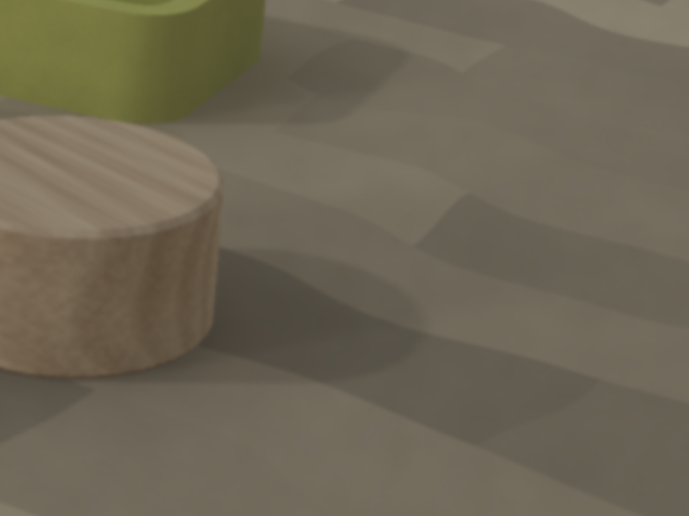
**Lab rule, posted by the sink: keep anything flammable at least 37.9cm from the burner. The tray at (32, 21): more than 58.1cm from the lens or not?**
No

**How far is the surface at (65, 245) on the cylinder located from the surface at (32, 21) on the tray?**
~14.1cm

